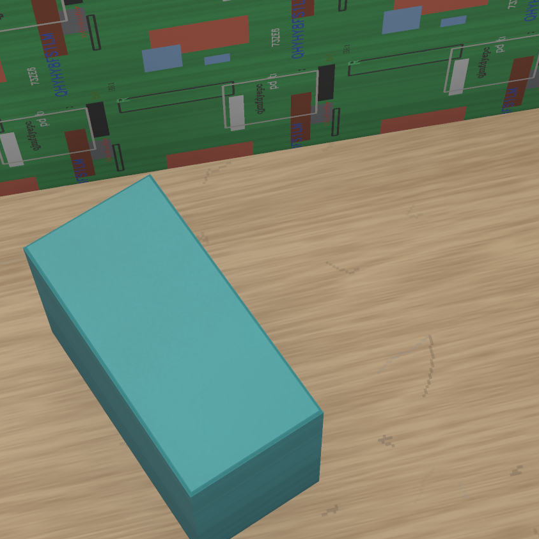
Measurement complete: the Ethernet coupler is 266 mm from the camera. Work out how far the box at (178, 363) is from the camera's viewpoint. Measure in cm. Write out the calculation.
True span ≈ 9.0 cm
Edges: (82, 213), (277, 507)
Apparent span = sqrt((277 - 82)^2 + (507 - 213)^2) = 353 px
Focal length ≈ 1550 px
Distance = focal length * true span / apparent span = 1550 * 9.0 / 353 = 39.5 cm
